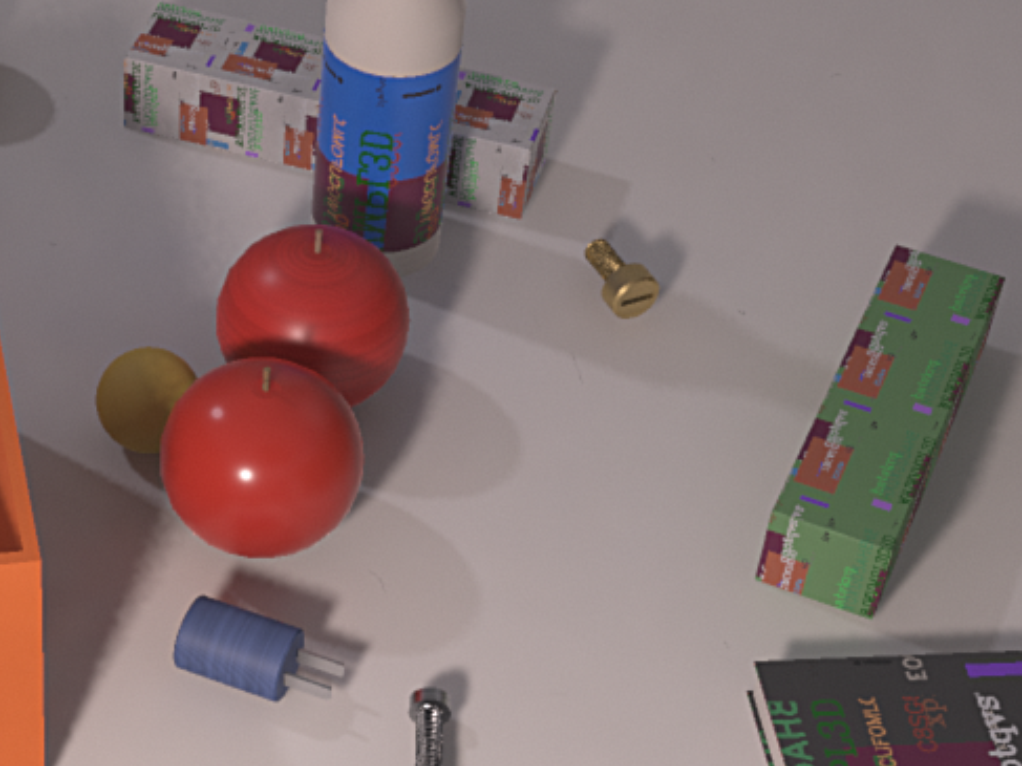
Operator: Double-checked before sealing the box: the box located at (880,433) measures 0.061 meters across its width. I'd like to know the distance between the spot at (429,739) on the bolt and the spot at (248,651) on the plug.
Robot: 0.094 meters.
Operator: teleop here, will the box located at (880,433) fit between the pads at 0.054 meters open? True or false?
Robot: False.
